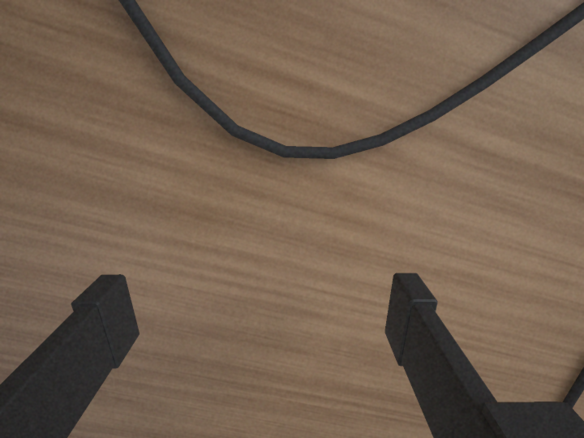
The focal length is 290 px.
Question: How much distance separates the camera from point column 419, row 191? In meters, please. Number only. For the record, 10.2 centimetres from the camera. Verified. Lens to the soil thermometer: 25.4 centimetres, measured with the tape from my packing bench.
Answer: 0.102

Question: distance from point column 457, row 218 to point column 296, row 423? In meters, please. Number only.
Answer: 0.125

